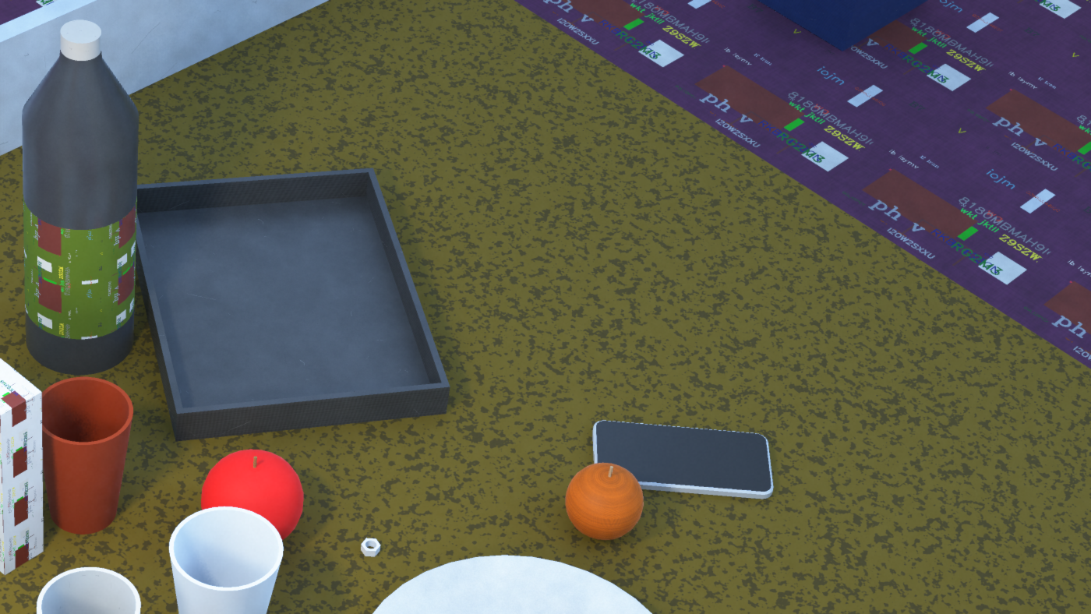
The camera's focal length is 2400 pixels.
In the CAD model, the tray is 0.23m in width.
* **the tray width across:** 0.23m
